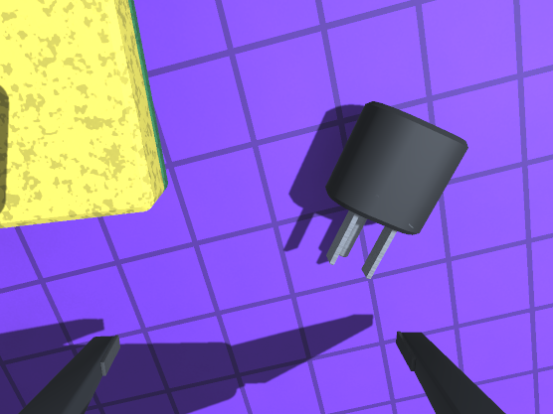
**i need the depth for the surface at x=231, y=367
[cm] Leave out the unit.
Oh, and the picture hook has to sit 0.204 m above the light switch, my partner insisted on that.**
16.4

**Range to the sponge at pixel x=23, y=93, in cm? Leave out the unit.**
10.8

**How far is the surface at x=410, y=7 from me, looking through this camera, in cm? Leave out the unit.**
13.1

